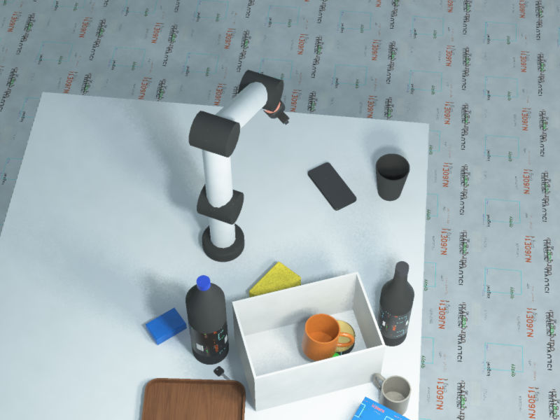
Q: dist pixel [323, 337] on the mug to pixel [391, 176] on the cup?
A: 0.52 meters
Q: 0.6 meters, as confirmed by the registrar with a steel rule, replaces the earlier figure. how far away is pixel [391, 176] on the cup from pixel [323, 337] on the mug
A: 0.6 meters
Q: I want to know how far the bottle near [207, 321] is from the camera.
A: 2.83 meters
